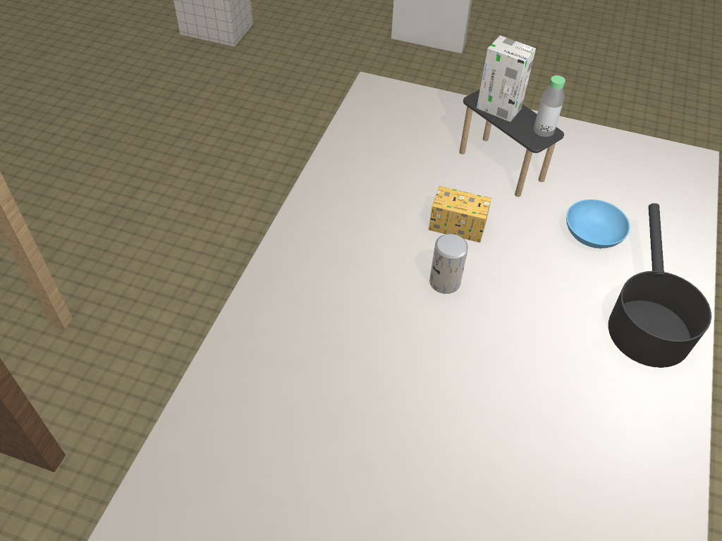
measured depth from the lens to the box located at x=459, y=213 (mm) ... 1550
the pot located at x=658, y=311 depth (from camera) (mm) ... 1482
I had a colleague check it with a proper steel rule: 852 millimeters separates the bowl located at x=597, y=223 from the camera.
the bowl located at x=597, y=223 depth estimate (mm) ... 852
